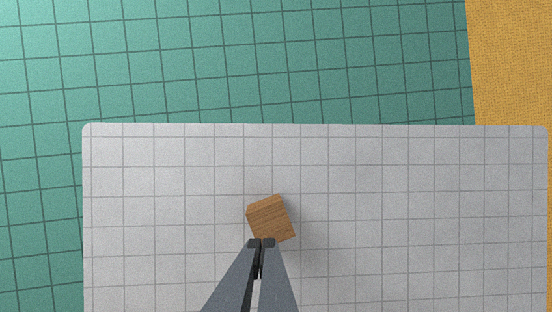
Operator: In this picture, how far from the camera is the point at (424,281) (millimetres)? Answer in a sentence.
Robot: The range from the camera to the point at (424,281) is 218 millimeters.
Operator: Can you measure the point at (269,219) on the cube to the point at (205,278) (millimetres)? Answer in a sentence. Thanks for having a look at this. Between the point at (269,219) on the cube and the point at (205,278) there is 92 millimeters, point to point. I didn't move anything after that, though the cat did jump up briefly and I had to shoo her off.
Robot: The vector from the point at (269,219) on the cube to the point at (205,278) has a length of 92 millimeters.
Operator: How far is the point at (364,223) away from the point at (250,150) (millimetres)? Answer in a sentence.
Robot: As the crow flies, the point at (364,223) to the point at (250,150) is 132 millimeters.
